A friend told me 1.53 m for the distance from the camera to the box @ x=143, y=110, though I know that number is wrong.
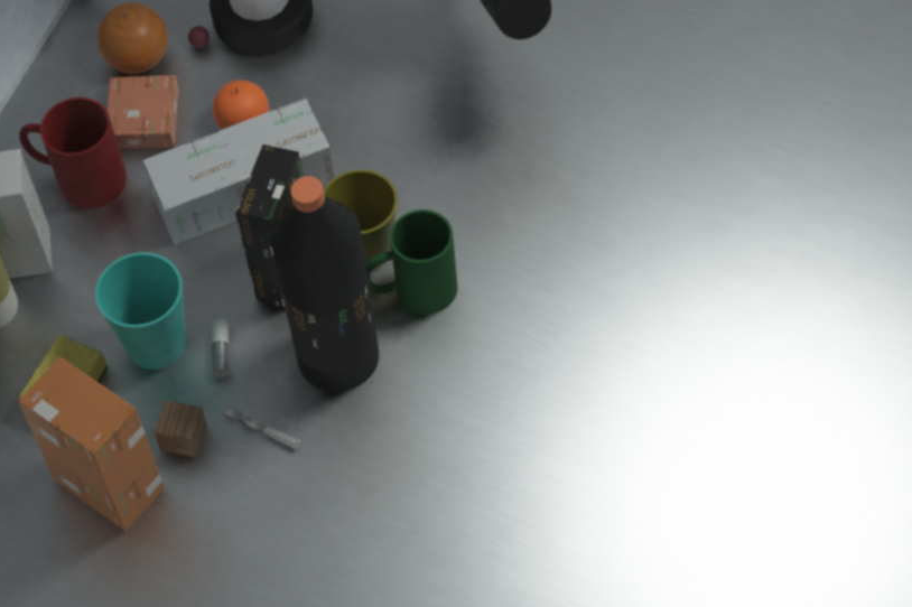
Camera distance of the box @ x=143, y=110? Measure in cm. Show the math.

True size ≈ 7.7 cm
Opposite edges: (109, 113), (176, 110)
Size in the image = √((176 - 109)² + (113 - 110)²) = 67 px
Focal length ≈ 2230 px
Distance = focal length × true size / size in the image = 2230 × 7.7 / 67 = 256.3 cm
